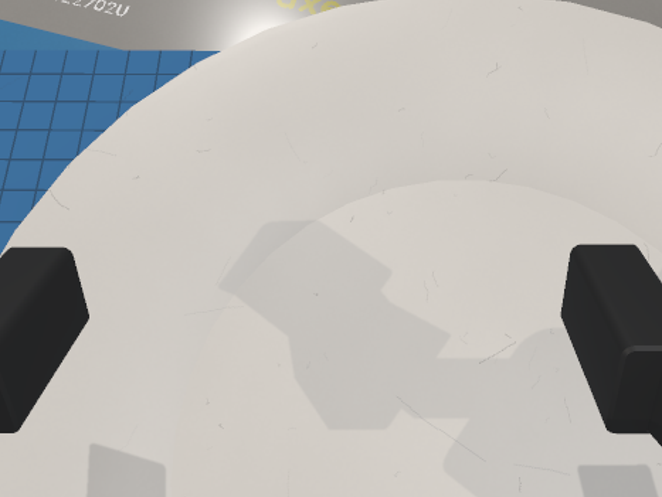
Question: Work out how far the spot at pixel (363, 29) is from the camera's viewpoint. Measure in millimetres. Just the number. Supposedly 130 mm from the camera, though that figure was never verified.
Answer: 163

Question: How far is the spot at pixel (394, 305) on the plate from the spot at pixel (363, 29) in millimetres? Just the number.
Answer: 69

